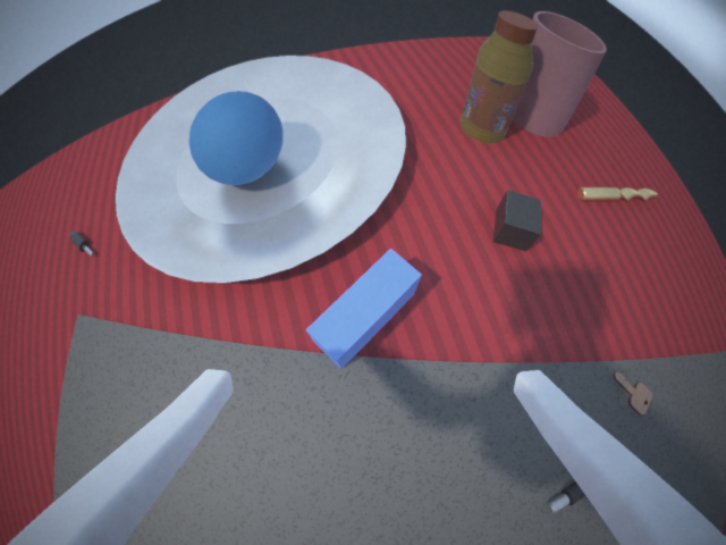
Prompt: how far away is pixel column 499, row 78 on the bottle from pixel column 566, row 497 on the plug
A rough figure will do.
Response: ~29 centimeters

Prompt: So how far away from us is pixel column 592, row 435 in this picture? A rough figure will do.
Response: It's roughly 7 centimeters from the lens.

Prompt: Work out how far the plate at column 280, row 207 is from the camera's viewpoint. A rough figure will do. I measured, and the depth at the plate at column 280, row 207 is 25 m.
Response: 25 m can't be right. It looks like about 25 centimeters.

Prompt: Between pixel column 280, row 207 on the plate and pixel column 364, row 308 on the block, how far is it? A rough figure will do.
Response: My estimate is 11 centimeters.

